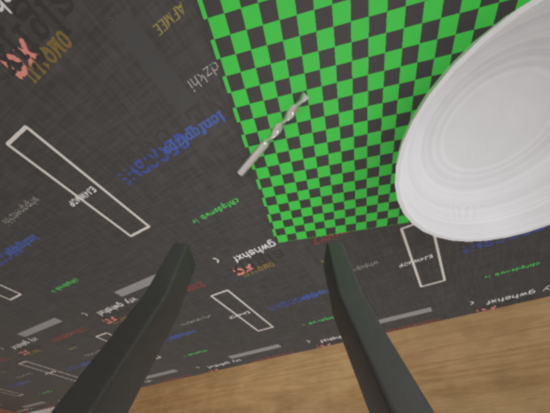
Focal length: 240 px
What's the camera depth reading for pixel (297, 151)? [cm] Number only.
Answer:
20.2
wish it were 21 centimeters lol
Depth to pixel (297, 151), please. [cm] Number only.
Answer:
20.2
